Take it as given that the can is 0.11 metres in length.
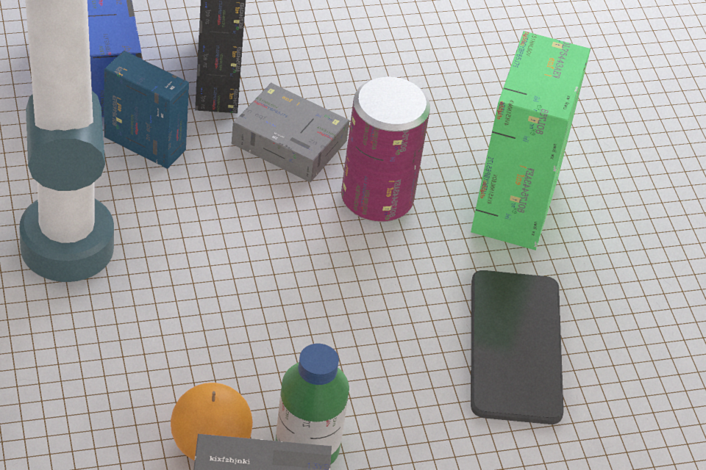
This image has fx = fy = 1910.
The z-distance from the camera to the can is 1.36 metres.
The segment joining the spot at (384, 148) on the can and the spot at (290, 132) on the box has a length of 0.11 metres.
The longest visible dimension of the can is 0.11 metres.
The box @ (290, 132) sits 1.44 metres from the camera.
